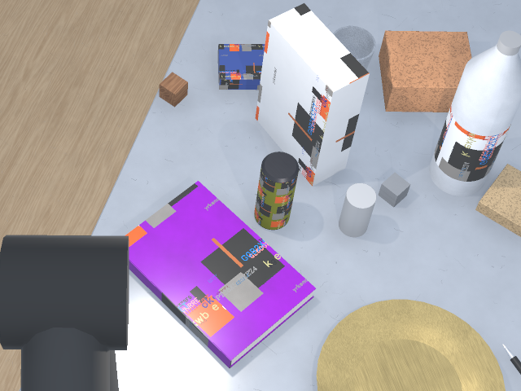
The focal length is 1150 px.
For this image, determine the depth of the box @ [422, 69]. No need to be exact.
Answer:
Close to 181 centimetres.
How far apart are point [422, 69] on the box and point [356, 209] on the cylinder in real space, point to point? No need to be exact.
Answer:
approx 30 centimetres
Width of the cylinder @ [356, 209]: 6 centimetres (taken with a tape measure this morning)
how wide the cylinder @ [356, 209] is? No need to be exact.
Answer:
6 centimetres wide.
